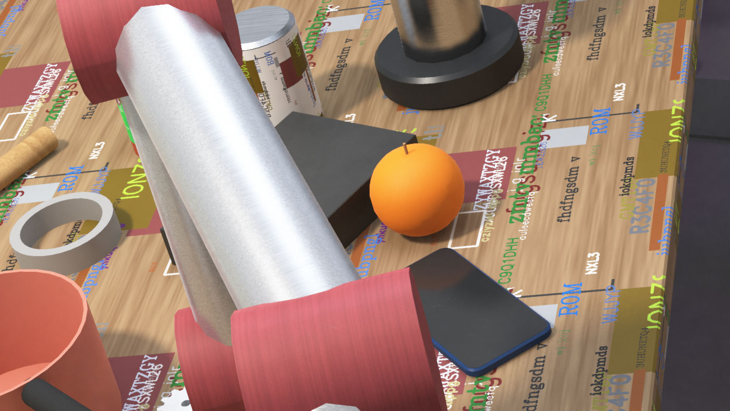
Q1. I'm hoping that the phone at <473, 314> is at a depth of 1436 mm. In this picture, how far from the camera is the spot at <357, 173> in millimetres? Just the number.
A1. 1783

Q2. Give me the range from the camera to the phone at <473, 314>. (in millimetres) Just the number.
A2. 1632

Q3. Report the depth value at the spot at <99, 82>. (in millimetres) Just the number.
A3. 1281

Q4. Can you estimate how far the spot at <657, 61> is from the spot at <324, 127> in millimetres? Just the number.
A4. 305

